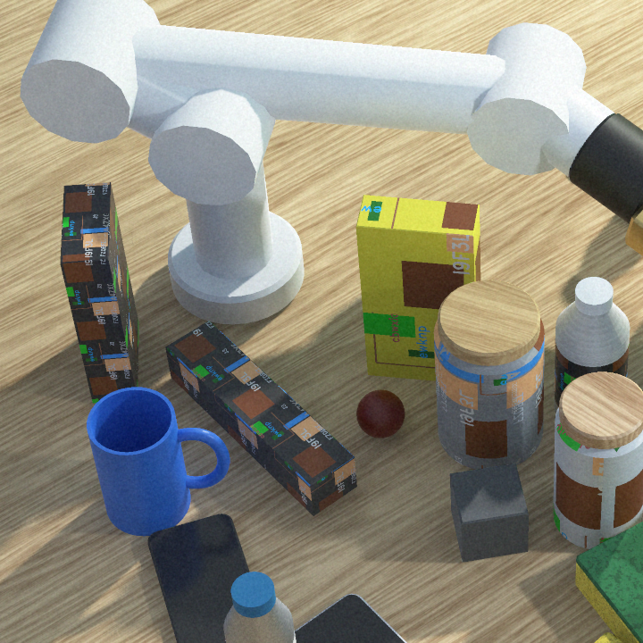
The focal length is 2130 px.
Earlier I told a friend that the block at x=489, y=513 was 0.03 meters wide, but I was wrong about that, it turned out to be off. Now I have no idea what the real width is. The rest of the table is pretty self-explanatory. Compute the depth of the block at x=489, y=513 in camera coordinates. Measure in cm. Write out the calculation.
Real size ≈ 5.7 cm
Edges: (453, 518), (526, 506)
Size in the image = √((526 − 453)² + (518 − 506)²) = 74 px
Distance = focal length × real size ÷ size in the image = 2130 × 5.7 ÷ 74 = 164.1 cm
